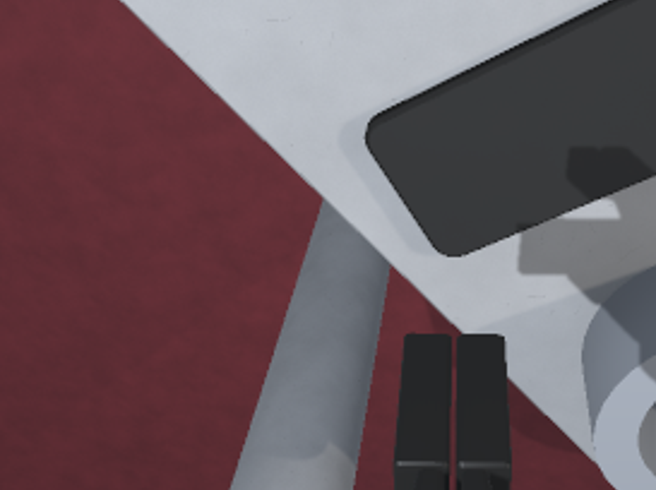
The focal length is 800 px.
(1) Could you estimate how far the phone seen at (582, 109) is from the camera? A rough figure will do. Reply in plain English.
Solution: The depth is 27 centimetres.
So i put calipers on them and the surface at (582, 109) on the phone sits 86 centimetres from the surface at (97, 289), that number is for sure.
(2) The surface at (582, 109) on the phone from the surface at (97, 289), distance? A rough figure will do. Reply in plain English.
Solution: 86 centimetres, as you mentioned.
